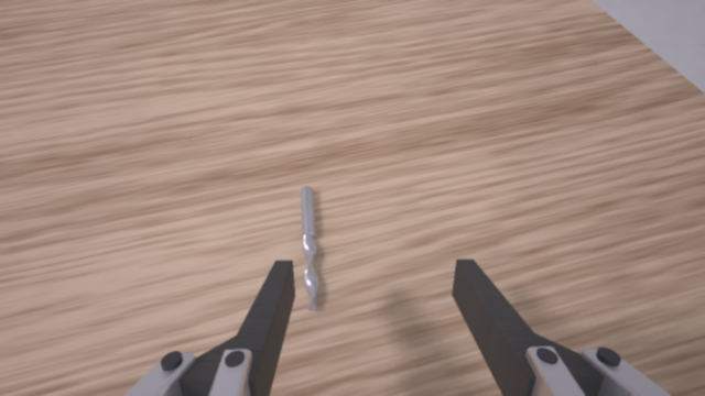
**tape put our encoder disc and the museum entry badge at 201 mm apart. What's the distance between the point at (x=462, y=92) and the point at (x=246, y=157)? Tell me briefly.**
Going straight from the point at (x=462, y=92) to the point at (x=246, y=157) covers 195 mm.

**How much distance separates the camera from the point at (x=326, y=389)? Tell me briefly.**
The camera sees the point at (x=326, y=389) at a depth of 161 mm.

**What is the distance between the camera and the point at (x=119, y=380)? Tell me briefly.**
The distance between the lens and the point at (x=119, y=380) is 165 mm.

